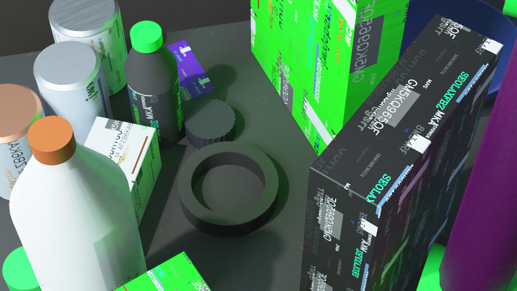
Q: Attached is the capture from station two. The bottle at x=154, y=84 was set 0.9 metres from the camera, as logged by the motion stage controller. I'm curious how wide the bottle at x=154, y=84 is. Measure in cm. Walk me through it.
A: Distance = 90.0 cm (as stated)
Edges: (127, 89), (178, 80)
Apparent size = sqrt((178 - 127)**2 + (89 - 80)**2) = 52 px
Focal length ~ 910 px
Physical size = distance * apparent size / focal length = 90.0 * 52 / 910 = 5.1 cm
